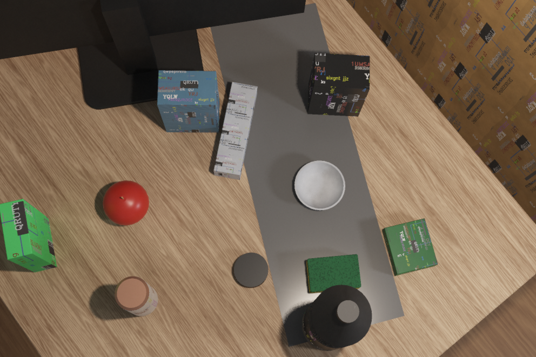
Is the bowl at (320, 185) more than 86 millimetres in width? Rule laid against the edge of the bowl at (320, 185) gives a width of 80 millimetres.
nope
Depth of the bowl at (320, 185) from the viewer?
roughly 1315 millimetres
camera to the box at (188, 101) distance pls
roughly 1191 millimetres
